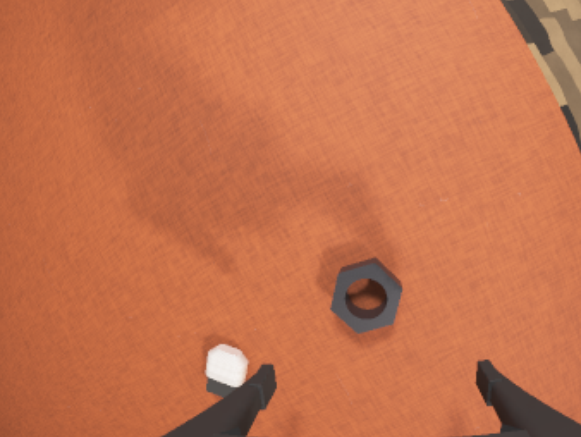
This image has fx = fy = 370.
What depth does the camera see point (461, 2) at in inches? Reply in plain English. Somewhere near 8 in.
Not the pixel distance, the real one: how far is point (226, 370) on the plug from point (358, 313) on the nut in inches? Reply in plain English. ~3.9 in
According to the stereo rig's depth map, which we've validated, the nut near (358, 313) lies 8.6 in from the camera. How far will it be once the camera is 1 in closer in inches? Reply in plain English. Going by the figure you gave, it's 7.6 in.
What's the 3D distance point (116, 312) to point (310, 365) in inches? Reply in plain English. It comes to 6.4 in.
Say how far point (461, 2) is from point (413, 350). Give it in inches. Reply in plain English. 9.4 in
